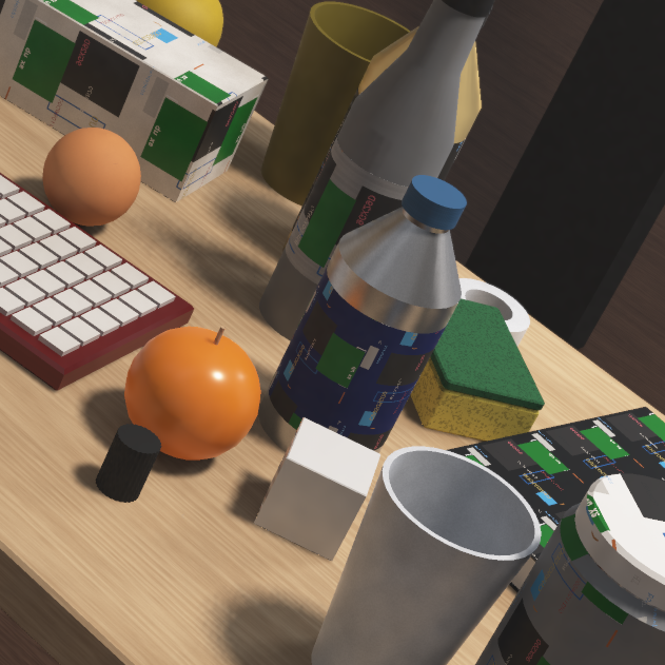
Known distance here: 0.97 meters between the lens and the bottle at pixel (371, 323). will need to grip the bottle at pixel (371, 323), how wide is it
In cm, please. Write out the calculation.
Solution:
Distance from the camera ≈ 97.0 cm, as given
Edges: (315, 291), (432, 350)
Size in pixels = √((432 - 315)² + (350 - 291)²) = 131 px
Focal length ≈ 2190 px
True size = distance from the camera · size in pixels / focal length = 97.0 · 131 / 2190 = 5.8 cm
